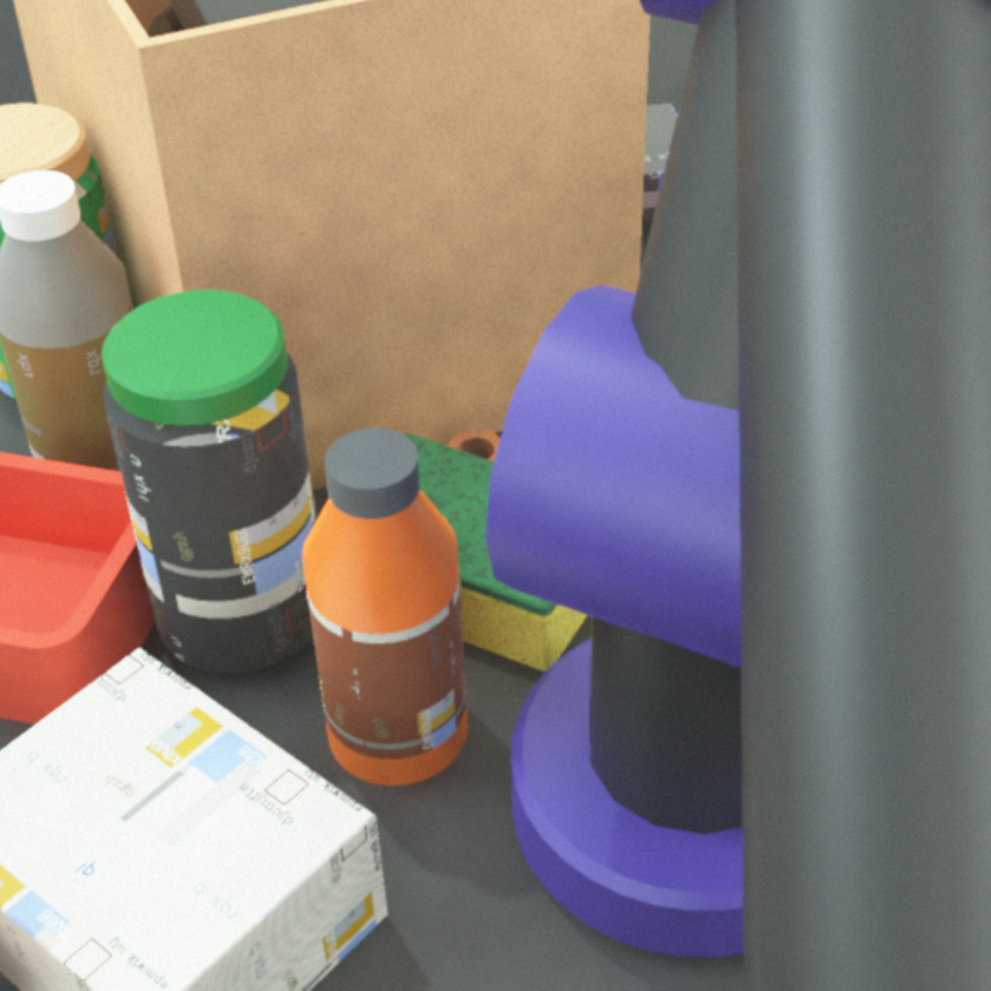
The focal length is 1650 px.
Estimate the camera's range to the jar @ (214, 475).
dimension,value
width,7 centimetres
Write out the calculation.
Physical span ≈ 7.0 cm (as stated)
Edges: (127, 502), (307, 460)
Span in the image = √((307 - 127)² + (502 - 460)²) = 185 px
Distance from the camera = focal length × physical span / span in the image = 1650 × 7.0 / 185 = 62.4 cm
